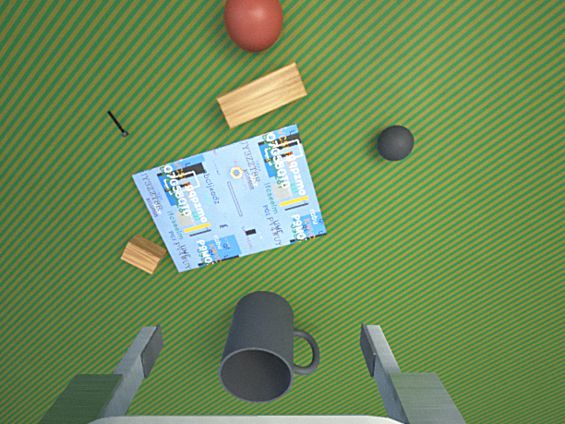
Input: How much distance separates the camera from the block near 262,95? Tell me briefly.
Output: 31.3 cm, roughly.
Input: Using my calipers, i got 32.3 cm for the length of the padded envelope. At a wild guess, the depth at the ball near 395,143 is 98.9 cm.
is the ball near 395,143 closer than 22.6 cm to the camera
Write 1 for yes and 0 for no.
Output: 0
